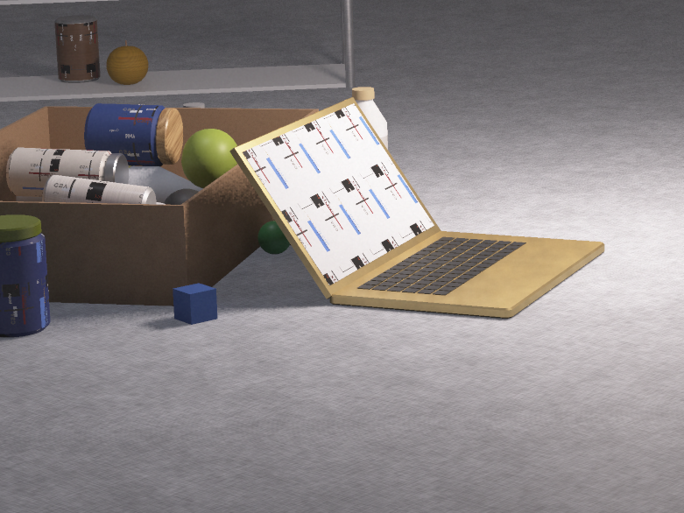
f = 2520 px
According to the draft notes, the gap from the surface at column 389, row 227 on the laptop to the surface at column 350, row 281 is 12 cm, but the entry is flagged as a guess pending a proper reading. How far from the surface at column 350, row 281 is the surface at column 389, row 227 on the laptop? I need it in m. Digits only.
0.16
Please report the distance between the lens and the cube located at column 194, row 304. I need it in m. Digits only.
2.85
